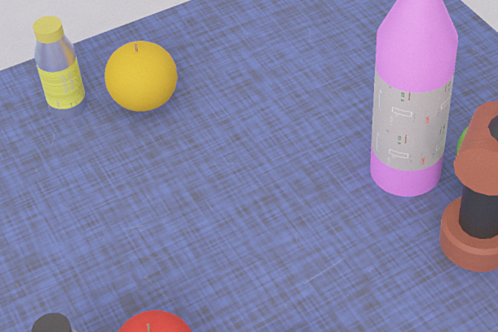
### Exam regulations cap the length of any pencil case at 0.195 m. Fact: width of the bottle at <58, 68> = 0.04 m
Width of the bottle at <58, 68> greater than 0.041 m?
no

